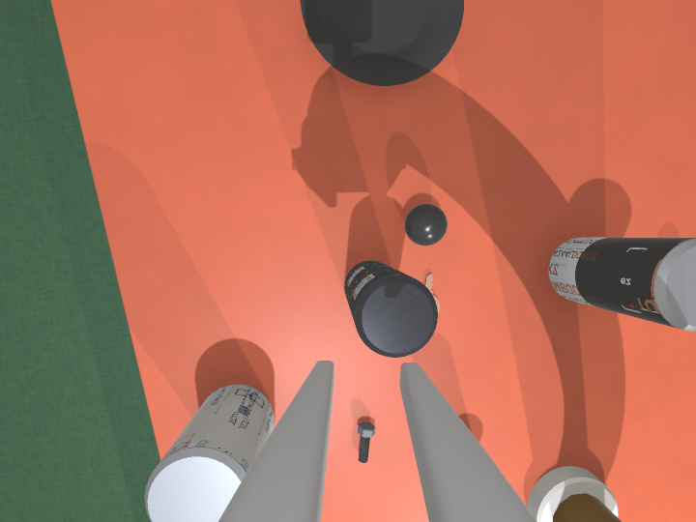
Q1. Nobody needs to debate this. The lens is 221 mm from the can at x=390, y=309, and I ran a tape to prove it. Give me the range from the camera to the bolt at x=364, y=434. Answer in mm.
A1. 357

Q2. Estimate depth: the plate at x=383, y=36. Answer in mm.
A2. 341

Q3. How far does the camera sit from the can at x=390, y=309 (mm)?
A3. 221

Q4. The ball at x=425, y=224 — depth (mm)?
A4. 320

